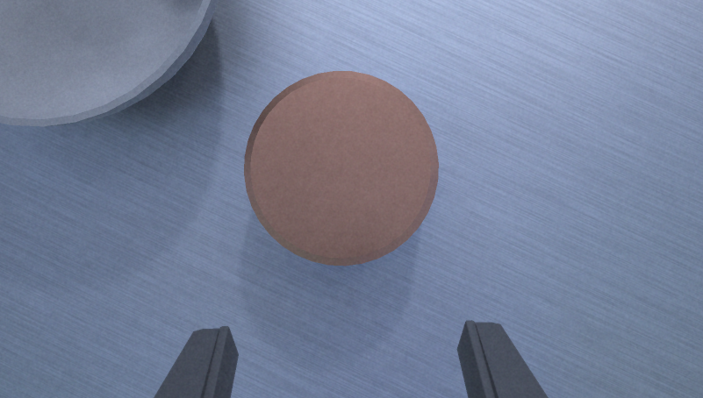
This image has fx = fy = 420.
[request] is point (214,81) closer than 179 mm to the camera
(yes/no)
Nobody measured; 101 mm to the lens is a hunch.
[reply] no
